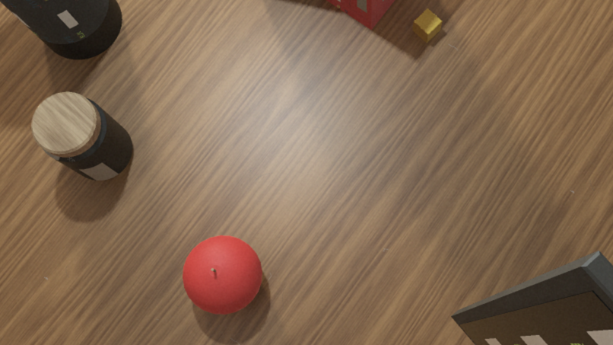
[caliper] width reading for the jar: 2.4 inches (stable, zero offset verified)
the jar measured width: 2.4 inches.
